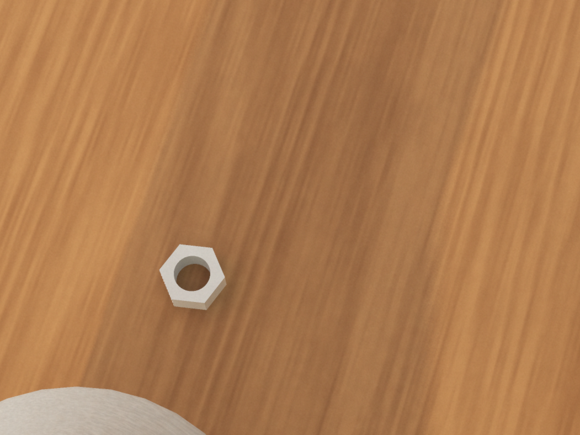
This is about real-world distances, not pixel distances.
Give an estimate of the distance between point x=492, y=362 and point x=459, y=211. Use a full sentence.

The distance from point x=492, y=362 to point x=459, y=211 is 3.6cm.

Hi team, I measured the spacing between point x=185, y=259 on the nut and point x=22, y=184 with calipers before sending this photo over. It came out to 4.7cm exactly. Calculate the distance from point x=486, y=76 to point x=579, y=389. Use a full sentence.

From point x=486, y=76 to point x=579, y=389 it is 8.3cm.

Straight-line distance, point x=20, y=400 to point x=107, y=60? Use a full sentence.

A string stretched from point x=20, y=400 to point x=107, y=60 would measure 16.6cm.

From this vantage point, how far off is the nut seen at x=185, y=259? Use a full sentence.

The nut seen at x=185, y=259 sits 39.2cm from the camera.

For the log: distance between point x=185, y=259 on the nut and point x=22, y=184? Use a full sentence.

The direct distance between point x=185, y=259 on the nut and point x=22, y=184 works out to 4.7cm.

